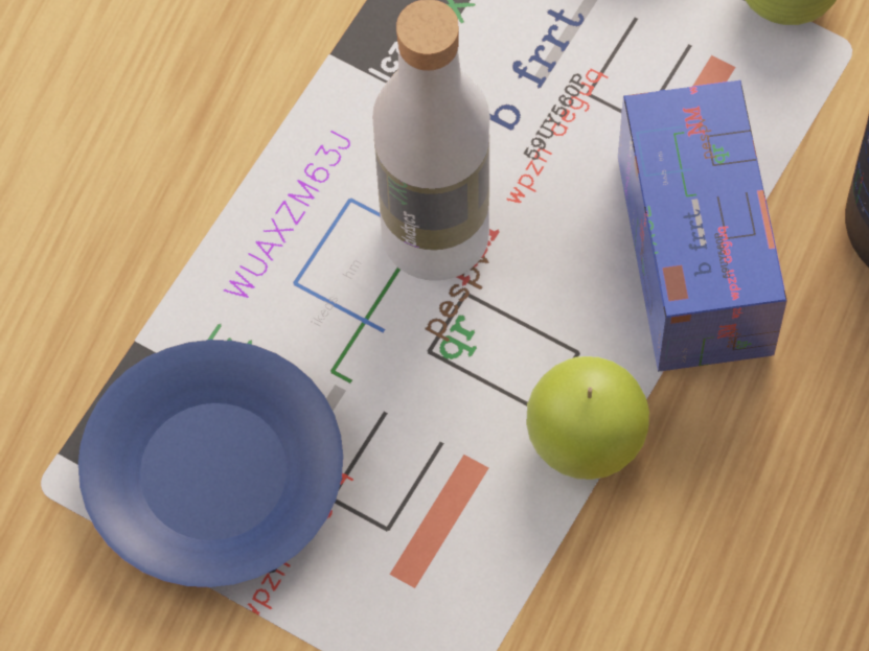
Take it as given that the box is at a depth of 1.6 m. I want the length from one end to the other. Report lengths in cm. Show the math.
Depth = 160.0 cm (your figure)
Edges: (675, 89), (727, 362)
Size in pixels = √((727 − 675)² + (362 − 89)²) = 278 px
Focal length ≈ 2910 px
Actual size = depth × size in pixels / focal length = 160.0 × 278 / 2910 = 15.3 cm
